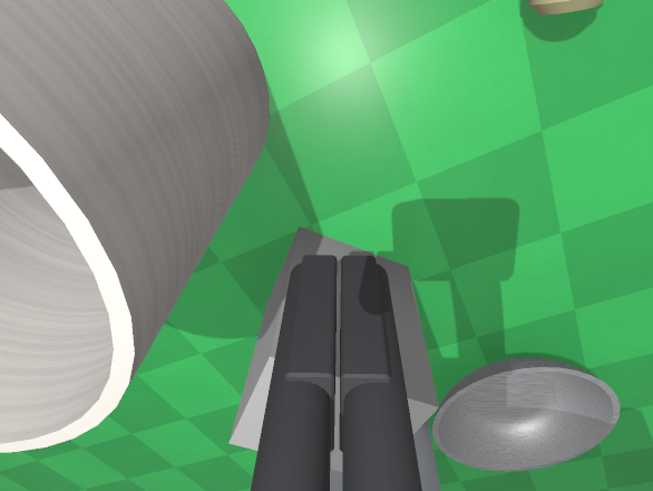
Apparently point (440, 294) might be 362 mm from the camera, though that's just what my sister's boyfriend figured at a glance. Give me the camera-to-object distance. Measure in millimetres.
181
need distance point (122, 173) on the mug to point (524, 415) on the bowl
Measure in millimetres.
251
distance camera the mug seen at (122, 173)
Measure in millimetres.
51
